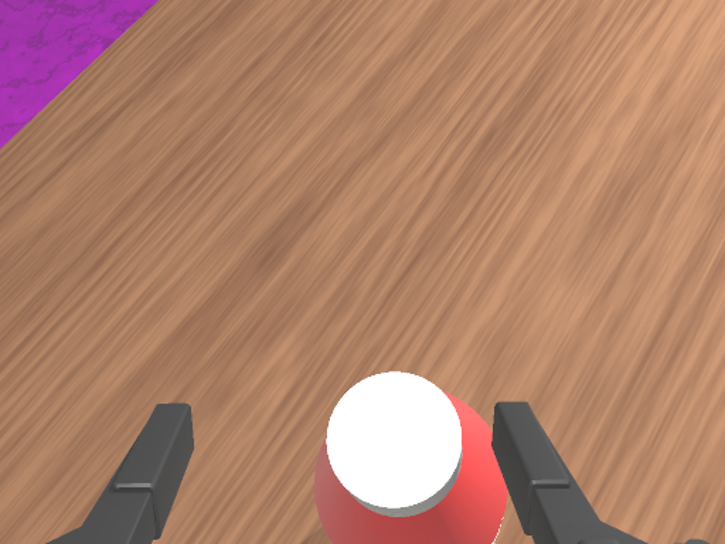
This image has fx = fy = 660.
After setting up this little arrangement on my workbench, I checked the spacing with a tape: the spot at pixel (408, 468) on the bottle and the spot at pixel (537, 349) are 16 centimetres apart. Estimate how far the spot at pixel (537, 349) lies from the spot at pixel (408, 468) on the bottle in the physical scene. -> 16 centimetres
